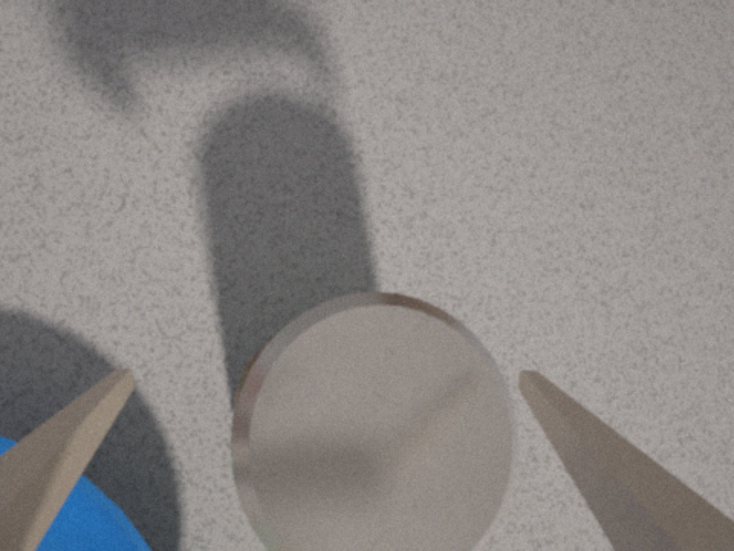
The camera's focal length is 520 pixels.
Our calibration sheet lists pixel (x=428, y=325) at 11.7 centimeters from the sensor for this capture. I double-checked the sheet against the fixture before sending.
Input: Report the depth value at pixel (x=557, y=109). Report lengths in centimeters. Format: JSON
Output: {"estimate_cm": 25.5}
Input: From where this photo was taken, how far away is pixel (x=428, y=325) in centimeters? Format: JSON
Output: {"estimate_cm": 11.7}
